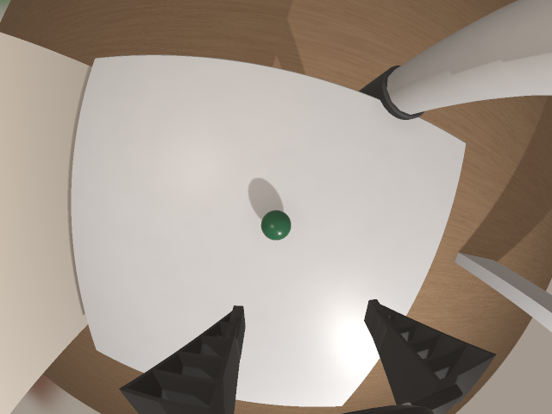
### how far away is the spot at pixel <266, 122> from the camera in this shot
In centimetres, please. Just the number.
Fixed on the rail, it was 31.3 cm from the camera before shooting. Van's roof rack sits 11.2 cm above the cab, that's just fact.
31.3

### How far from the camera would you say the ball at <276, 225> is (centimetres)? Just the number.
30.1

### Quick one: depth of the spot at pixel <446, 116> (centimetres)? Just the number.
109.2

